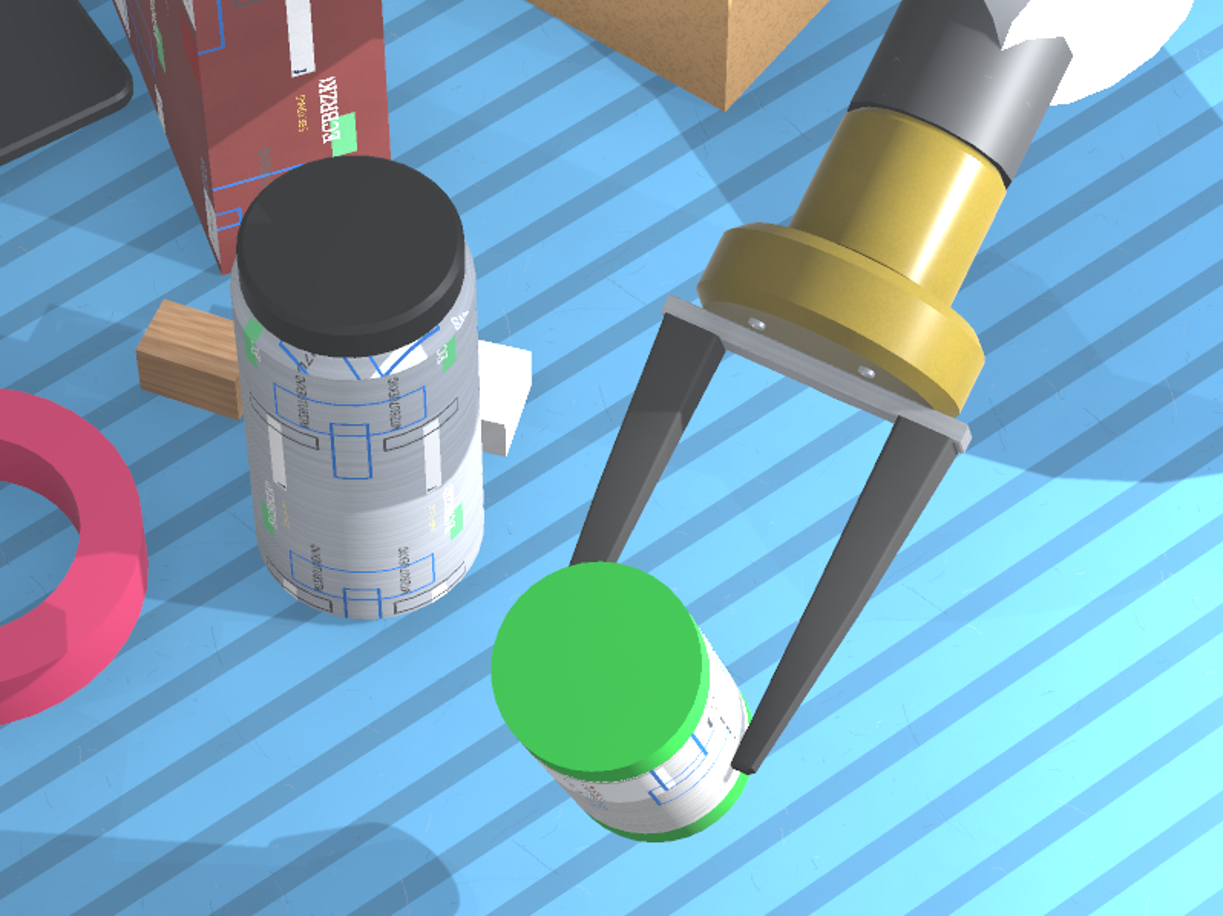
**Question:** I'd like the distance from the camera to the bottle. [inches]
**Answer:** roughly 47 inches

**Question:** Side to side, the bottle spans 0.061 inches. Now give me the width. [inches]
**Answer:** I think there's been a mix-up: it looks like 2 inches, not 0.061 inches.

